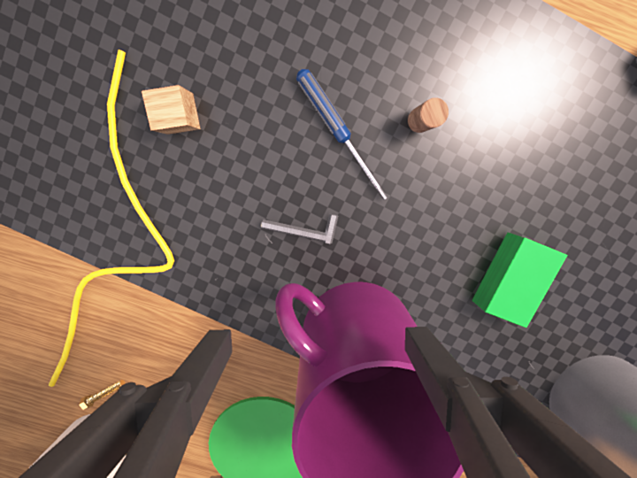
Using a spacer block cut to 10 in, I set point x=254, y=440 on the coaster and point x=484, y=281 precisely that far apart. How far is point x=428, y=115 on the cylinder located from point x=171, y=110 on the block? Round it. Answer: ~7 in
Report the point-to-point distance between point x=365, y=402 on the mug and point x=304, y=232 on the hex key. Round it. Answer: ~6 in
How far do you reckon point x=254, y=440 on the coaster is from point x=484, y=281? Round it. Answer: 10 in
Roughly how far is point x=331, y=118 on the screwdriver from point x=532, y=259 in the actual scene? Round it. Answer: ~7 in
